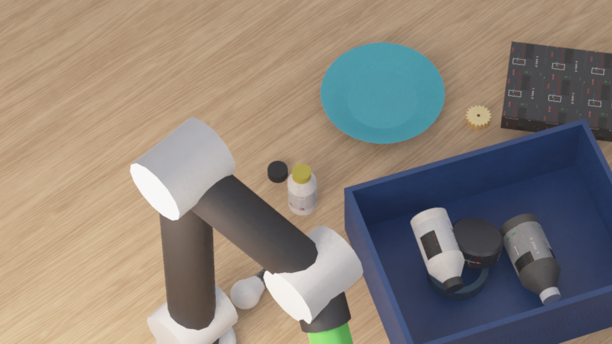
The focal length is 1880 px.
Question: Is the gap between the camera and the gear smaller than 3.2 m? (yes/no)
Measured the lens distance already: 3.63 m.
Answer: no

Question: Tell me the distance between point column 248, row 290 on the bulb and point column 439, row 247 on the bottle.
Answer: I get 0.35 m.

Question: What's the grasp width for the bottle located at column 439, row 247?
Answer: 0.07 m wide.

